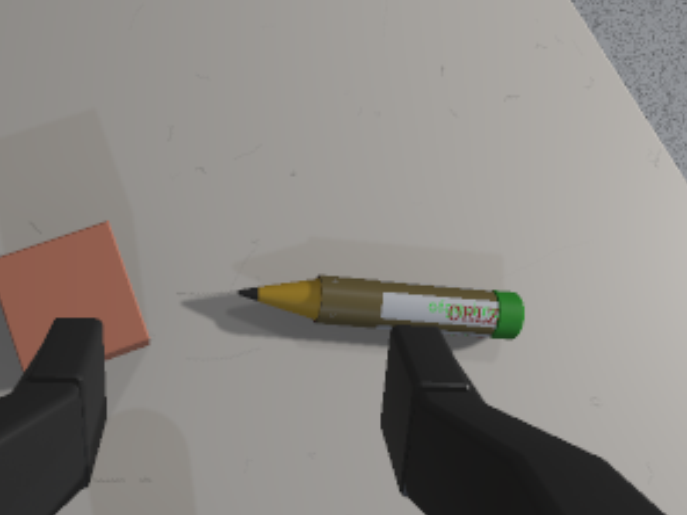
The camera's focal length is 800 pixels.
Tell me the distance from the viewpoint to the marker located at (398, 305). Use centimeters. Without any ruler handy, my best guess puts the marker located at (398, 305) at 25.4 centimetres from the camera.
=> 28.9
